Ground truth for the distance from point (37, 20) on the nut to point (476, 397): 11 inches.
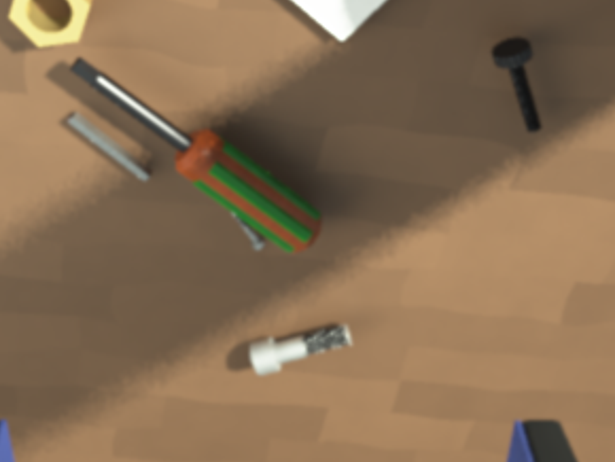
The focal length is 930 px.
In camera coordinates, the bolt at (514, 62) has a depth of 14 inches.
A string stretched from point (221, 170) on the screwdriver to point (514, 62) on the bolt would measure 5 inches.
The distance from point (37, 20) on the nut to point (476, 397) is 11 inches.
